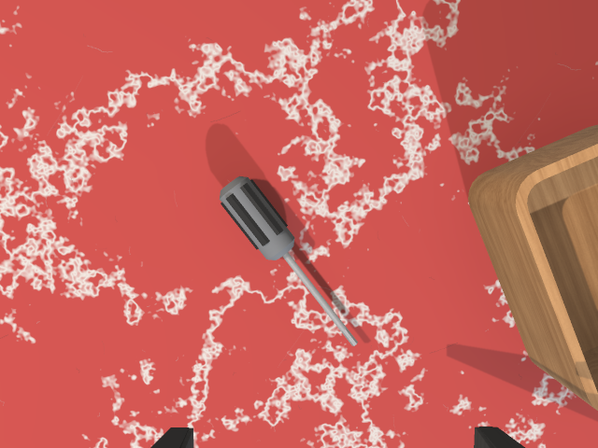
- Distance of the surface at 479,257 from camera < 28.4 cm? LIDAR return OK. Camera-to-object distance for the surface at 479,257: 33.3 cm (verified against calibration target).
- No
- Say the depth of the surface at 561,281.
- 33.2 cm
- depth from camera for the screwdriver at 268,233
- 30.2 cm
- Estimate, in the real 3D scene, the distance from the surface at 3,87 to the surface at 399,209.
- 27.8 cm
